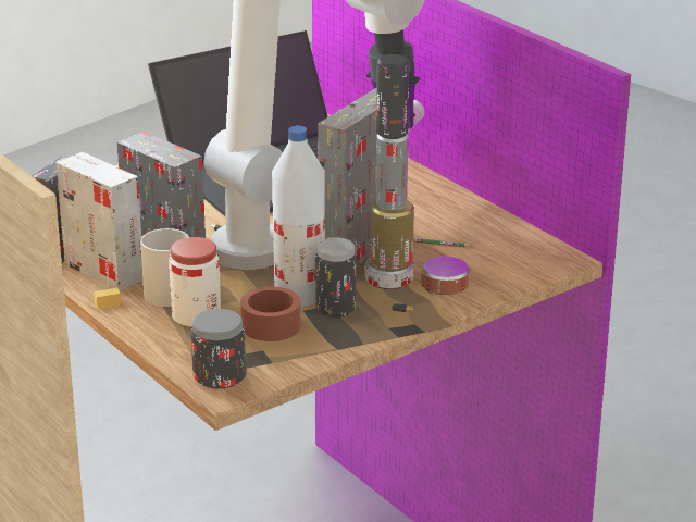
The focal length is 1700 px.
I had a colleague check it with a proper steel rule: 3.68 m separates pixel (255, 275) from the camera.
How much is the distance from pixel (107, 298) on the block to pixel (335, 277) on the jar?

0.49 m

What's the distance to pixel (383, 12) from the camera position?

3.68 m

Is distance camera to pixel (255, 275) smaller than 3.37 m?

no

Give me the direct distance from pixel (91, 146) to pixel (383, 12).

3.38 m

